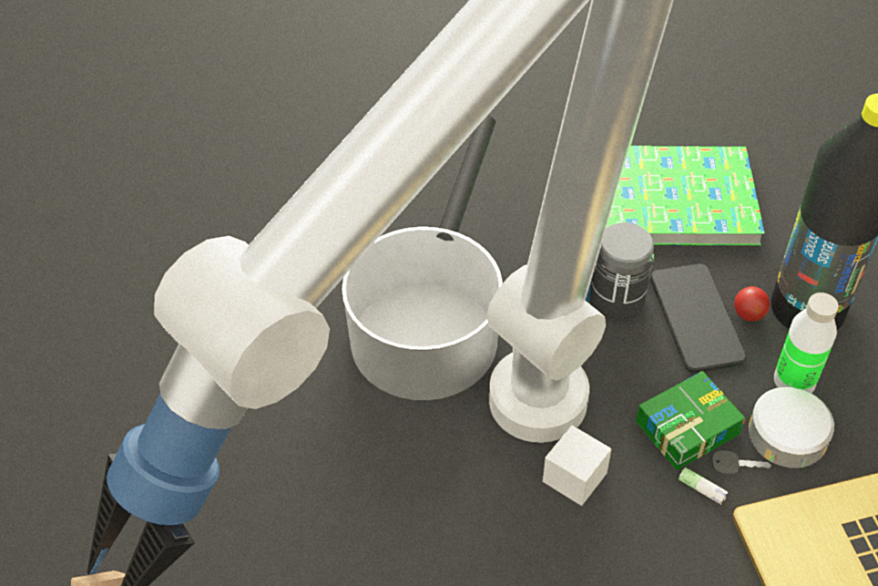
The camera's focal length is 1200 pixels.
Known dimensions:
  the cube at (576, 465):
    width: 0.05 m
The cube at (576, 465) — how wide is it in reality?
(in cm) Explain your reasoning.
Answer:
Real size = 5.0 cm (as stated)
Answer: 5.0 cm
